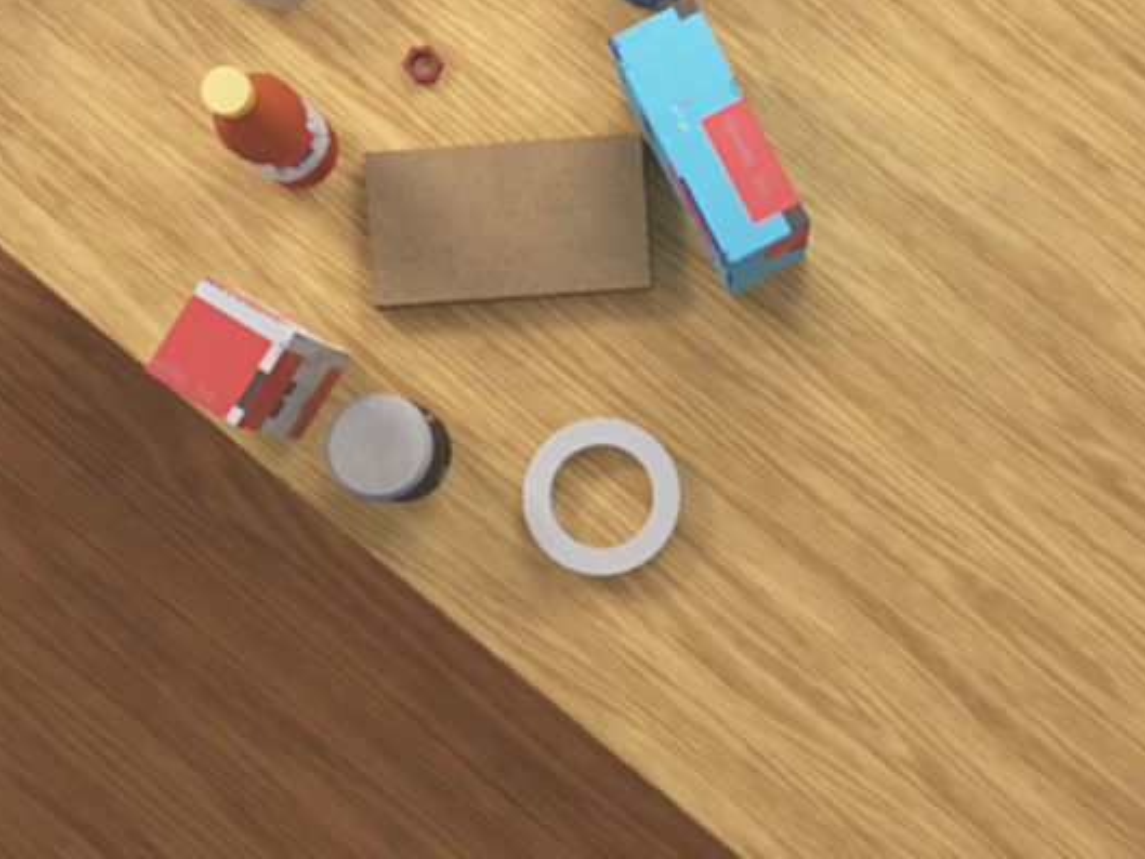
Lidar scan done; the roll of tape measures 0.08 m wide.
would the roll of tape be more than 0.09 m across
Nope
